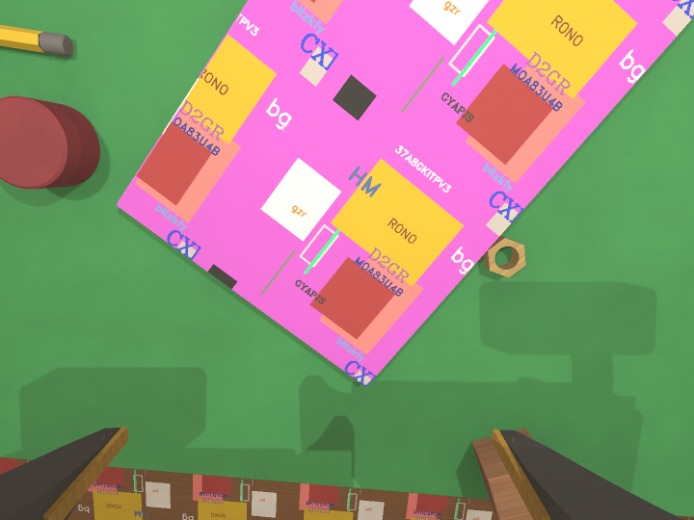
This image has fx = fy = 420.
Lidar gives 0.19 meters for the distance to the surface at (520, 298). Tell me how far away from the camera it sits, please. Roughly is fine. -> 0.19 meters
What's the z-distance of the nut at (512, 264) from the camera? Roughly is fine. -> 0.18 meters
